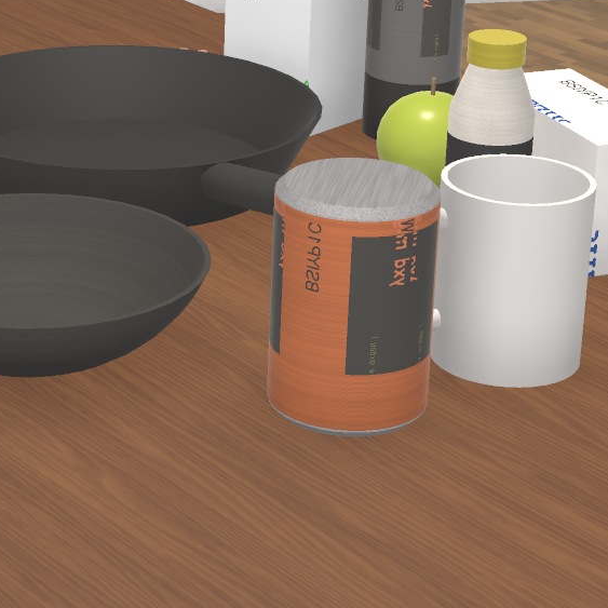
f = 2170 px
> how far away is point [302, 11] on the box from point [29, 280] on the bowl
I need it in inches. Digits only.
12.5
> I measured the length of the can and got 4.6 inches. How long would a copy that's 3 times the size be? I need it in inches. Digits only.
13.8
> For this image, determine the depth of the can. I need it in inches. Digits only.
34.5
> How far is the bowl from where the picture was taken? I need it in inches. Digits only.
40.7
